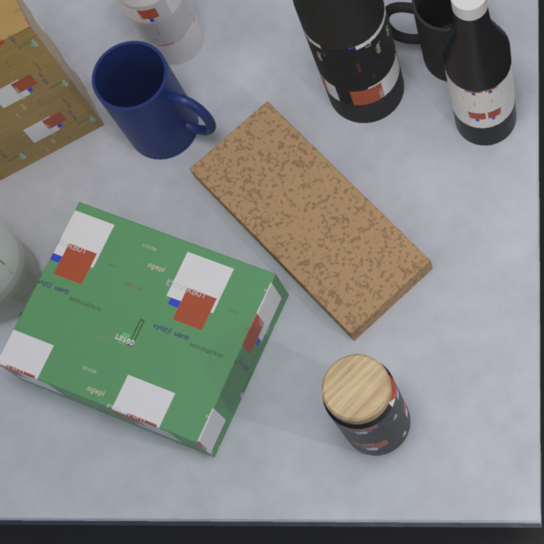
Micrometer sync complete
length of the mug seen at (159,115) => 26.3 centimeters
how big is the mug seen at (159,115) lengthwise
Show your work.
Real size = 26.3 cm (your figure)
So the length is 26.3 cm.
